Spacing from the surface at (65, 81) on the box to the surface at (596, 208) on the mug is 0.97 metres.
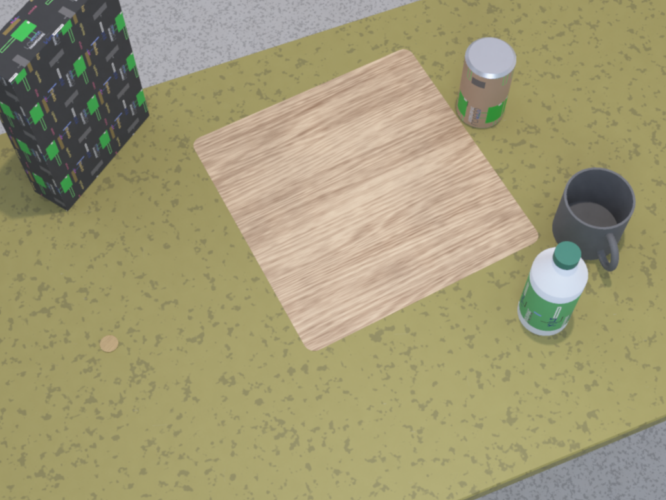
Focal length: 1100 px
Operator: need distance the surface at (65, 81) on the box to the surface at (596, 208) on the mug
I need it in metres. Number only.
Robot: 0.97
